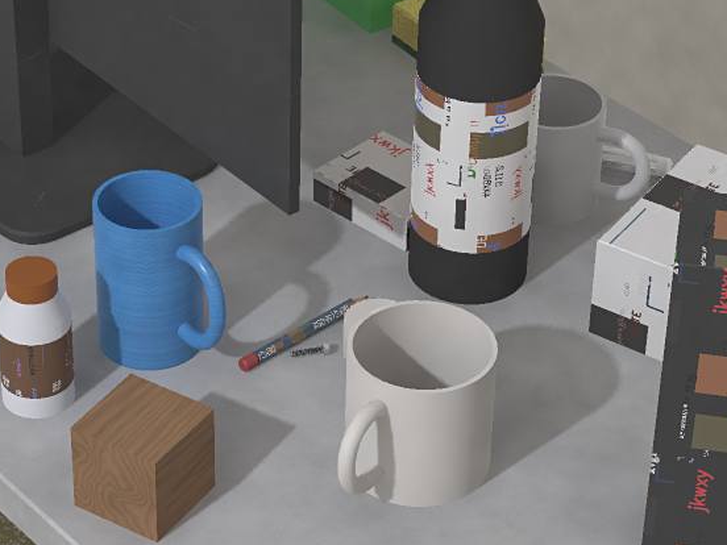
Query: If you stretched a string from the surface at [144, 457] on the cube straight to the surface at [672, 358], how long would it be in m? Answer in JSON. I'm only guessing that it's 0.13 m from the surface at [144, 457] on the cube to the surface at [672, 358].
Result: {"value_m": 0.29}
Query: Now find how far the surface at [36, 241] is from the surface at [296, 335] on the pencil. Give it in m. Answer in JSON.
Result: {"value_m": 0.2}
